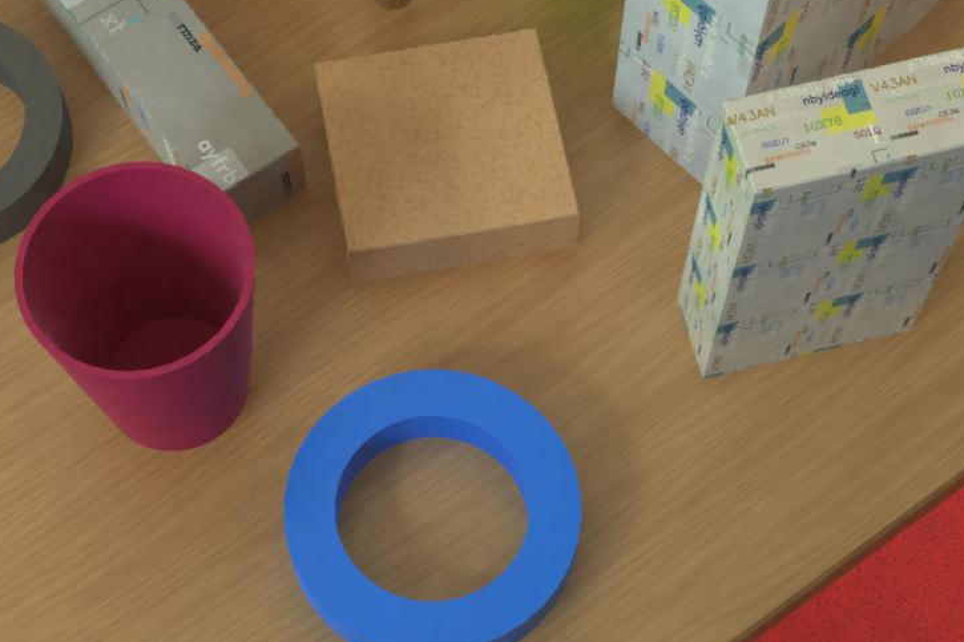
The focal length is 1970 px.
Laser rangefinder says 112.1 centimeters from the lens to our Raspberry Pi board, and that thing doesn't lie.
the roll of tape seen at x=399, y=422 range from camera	77.9 centimeters.
